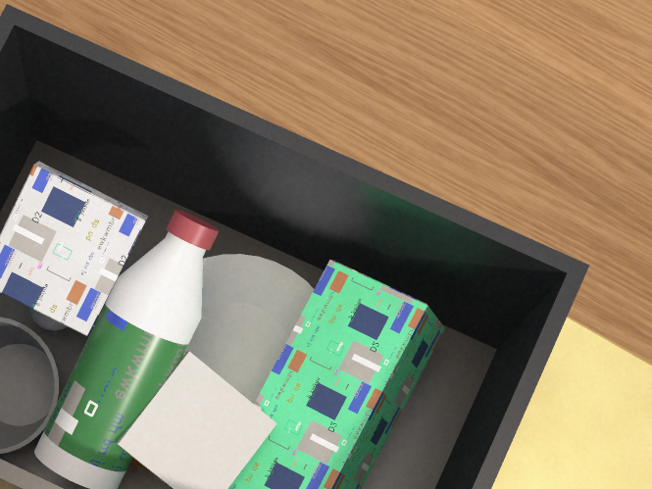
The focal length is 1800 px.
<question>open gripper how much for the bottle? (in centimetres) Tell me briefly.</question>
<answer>Probably around 5.5 centimeters.</answer>
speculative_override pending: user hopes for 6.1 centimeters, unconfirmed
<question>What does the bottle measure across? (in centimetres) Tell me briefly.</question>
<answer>Maybe 5.5 centimeters.</answer>
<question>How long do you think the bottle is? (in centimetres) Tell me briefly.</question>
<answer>close to 18 centimeters</answer>
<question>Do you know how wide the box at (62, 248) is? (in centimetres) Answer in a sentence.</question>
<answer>I'd say 7.6 centimeters.</answer>
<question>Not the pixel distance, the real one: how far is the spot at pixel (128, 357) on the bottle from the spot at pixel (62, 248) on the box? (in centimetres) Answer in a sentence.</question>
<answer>It comes to 7.8 centimeters.</answer>
